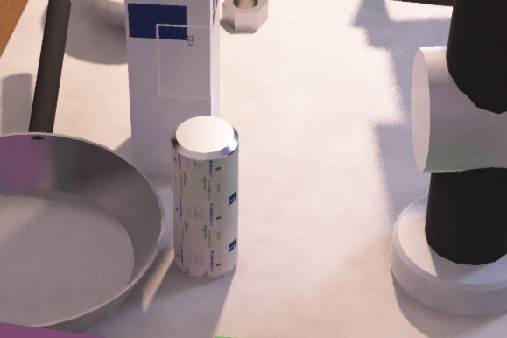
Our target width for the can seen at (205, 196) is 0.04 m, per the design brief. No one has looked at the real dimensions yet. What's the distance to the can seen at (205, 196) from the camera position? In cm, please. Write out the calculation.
Actual size ≈ 5.1 cm
Opposite edges: (172, 197), (237, 197)
Apparent size = 237 − 172 = 65 px
Focal length ≈ 1650 px
Depth = focal length × actual size / apparent size = 1650 × 5.1 / 65 = 129.5 cm
